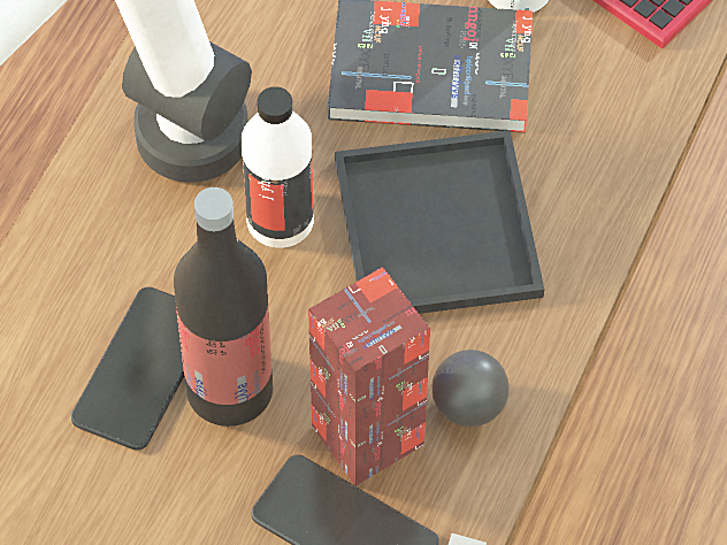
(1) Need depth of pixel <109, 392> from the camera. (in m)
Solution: 2.24
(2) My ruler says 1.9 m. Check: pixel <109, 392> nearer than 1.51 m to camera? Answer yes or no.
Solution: No.
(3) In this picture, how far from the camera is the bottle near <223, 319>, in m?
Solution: 1.76
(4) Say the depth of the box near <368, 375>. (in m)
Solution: 1.74
